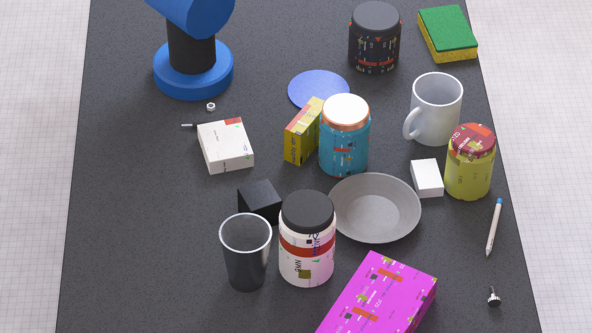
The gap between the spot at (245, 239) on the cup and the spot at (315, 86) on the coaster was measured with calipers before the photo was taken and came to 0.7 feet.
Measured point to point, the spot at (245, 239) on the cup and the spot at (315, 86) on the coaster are 0.7 feet apart.
